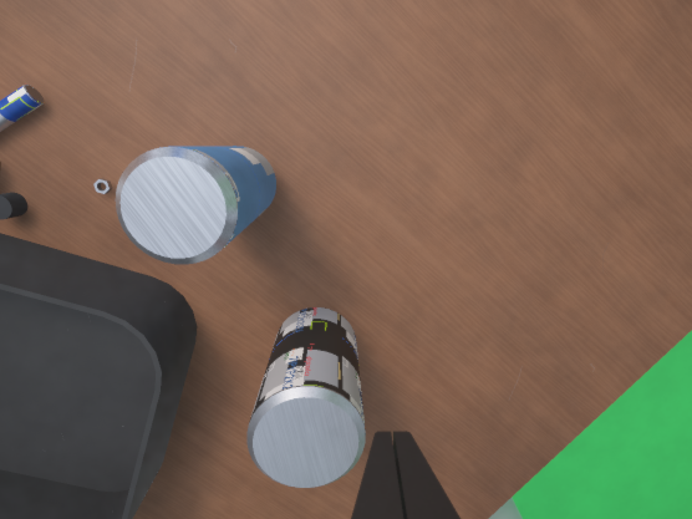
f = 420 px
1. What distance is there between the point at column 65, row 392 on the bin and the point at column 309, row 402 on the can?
24.7 cm
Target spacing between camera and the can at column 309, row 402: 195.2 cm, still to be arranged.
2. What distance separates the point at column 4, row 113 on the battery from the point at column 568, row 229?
41.6 cm
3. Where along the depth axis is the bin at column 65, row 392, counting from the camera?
35.5 cm
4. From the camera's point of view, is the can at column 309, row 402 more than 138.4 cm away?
nope
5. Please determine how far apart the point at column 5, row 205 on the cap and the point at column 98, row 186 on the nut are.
6 cm
